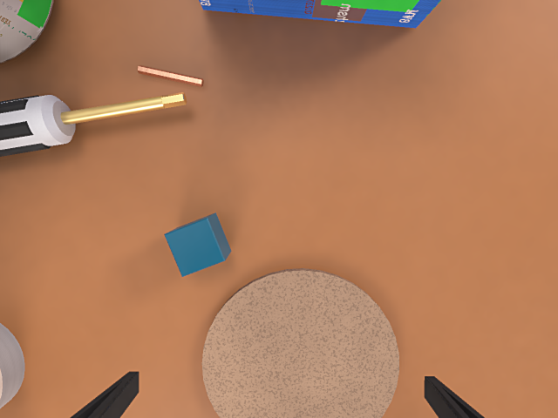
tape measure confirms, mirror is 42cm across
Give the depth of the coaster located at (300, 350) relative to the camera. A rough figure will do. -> Roughly 18cm.
